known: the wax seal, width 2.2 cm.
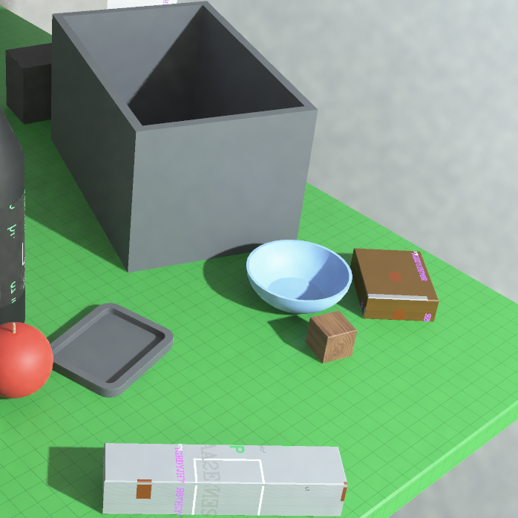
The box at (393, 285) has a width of 8 cm.
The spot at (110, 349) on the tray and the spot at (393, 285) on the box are 30.3 cm apart.
